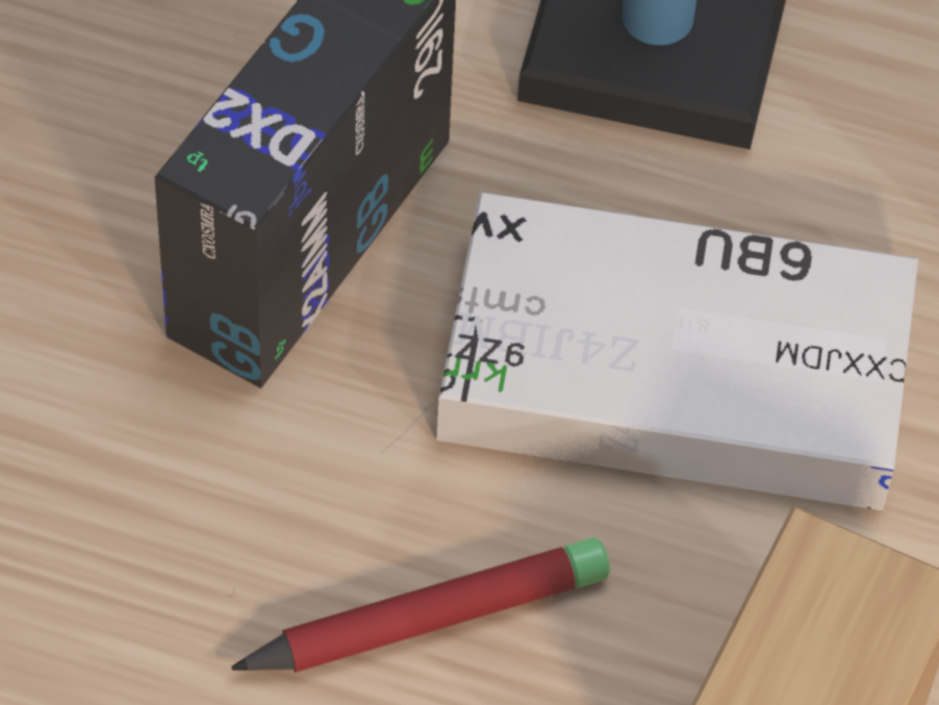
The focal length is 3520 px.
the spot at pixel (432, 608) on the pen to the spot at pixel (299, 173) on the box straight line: 105mm
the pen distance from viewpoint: 810mm
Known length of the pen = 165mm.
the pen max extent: 165mm
